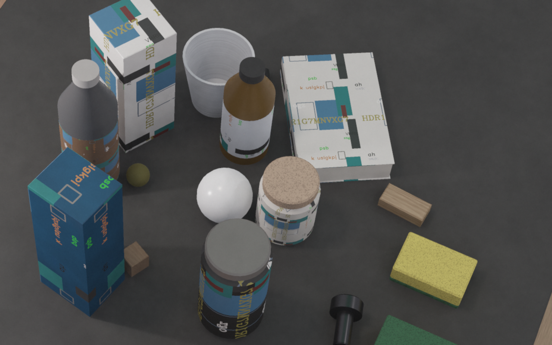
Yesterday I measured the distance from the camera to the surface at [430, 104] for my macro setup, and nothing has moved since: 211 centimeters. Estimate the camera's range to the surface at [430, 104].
211 centimeters
